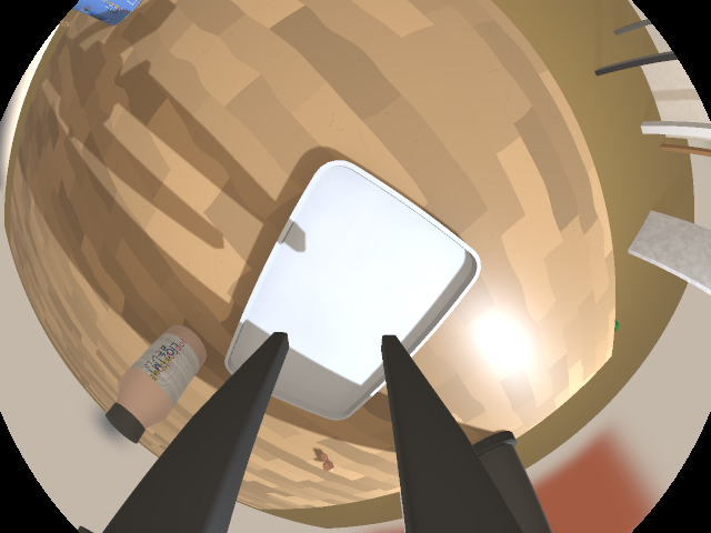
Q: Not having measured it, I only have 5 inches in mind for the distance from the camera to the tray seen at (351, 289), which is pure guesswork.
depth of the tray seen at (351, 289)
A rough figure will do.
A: About 6 inches.
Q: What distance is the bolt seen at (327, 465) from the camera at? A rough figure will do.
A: About 9 inches.
